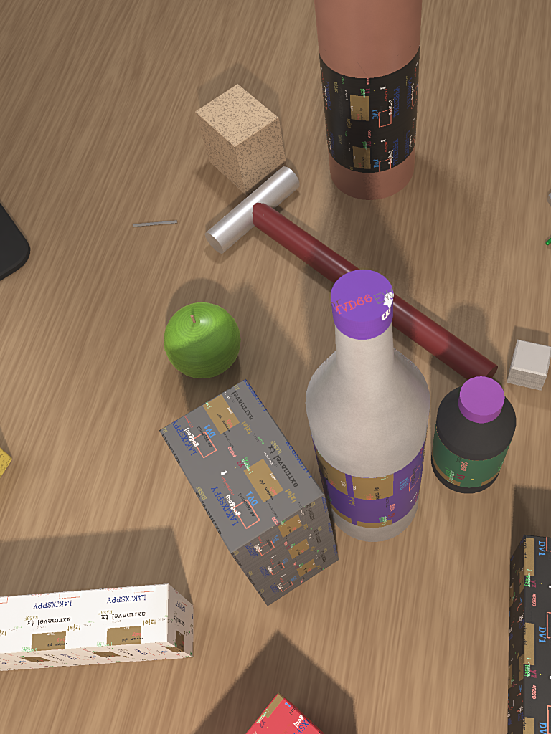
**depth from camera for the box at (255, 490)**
468 mm

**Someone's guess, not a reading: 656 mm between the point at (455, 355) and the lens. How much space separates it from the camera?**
651 mm

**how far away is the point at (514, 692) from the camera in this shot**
516 mm

